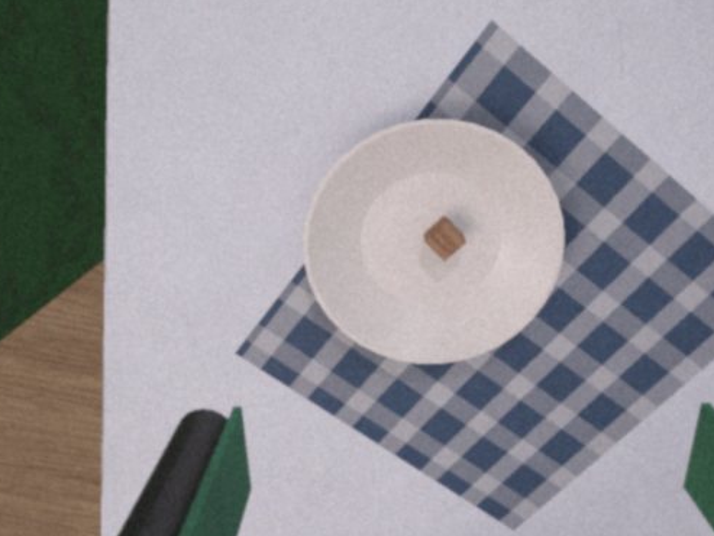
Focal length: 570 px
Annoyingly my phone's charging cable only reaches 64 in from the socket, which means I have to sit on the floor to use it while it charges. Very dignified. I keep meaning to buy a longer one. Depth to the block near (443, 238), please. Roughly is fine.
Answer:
I'd say 14 in.
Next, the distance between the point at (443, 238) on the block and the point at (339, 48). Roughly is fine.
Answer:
I'd say 5 in.
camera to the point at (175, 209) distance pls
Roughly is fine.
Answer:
It's 15 in away.
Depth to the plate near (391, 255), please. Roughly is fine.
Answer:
The camera is 15 in from the plate near (391, 255).
